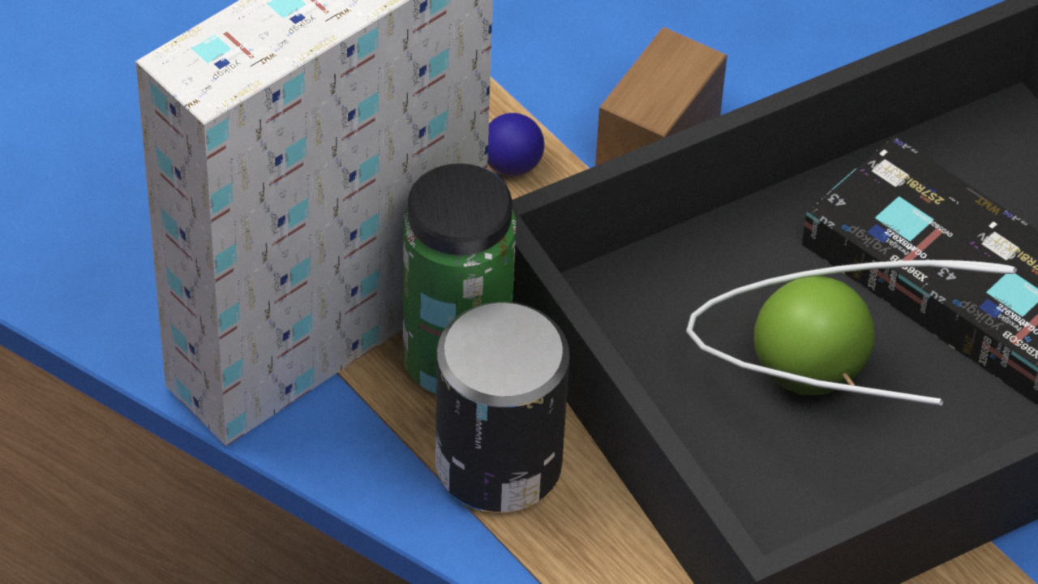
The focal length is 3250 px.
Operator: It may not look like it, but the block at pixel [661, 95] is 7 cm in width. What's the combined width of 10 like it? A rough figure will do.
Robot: 70 cm
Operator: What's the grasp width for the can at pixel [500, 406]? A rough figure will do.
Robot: About 10 cm
